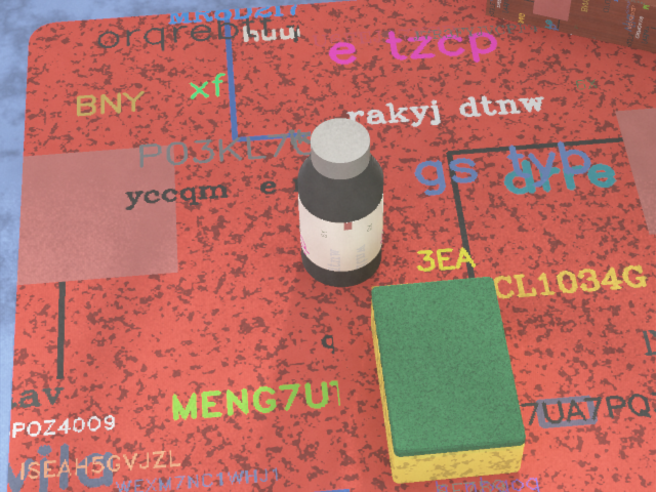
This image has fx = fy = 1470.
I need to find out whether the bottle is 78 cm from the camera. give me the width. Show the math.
Depth ≈ 76.5 cm
Edges: (298, 202), (382, 202)
Apparent span = 382 - 298 = 84 px
True span = depth · apparent span / focal length = 76.5 · 84 / 1470 = 4.4 cm
